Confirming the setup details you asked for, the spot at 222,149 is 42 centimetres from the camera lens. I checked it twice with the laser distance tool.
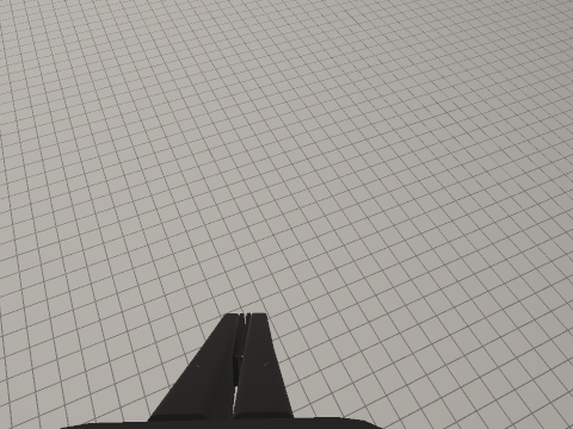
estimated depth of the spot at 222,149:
42 centimetres
